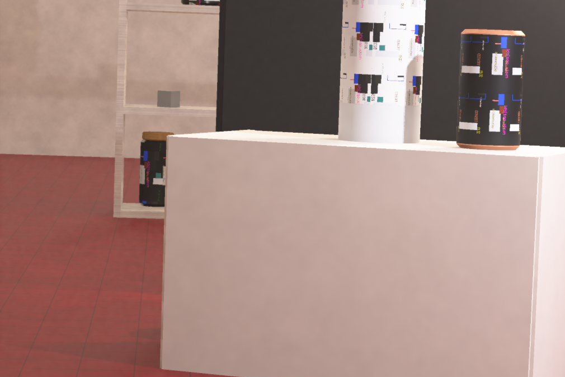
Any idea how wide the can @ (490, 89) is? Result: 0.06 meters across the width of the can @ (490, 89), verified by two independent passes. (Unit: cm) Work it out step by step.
Real size ≈ 6.0 cm (as stated)
There's nothing to calculate: the width is 6.0 cm.
